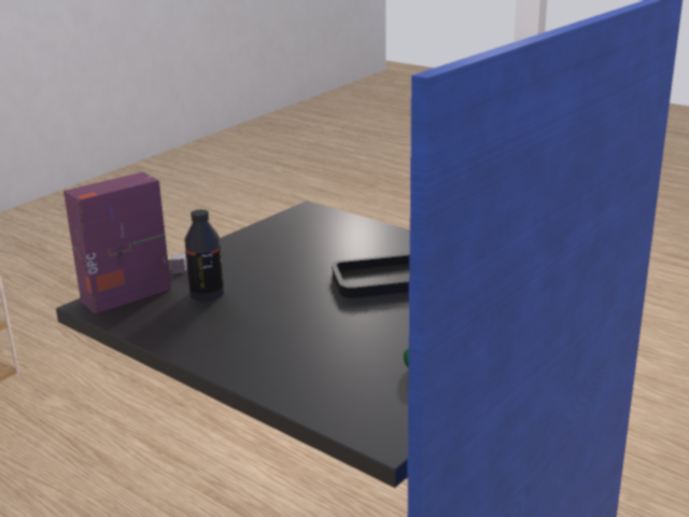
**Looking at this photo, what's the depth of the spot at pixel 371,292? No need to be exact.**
The spot at pixel 371,292 sits about 1.6 m away.

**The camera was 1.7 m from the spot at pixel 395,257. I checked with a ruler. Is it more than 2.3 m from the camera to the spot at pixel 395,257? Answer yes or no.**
No.

